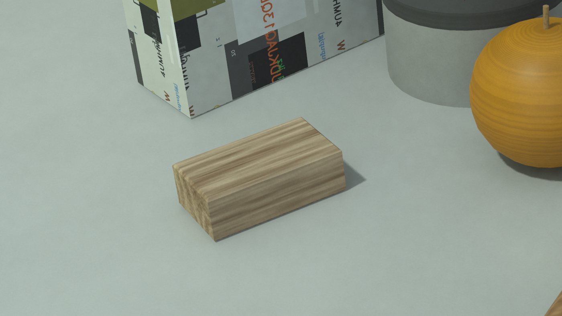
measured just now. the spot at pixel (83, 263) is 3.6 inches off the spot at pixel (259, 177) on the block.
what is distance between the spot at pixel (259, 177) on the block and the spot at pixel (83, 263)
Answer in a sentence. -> From the spot at pixel (259, 177) on the block to the spot at pixel (83, 263) it is 3.6 inches.
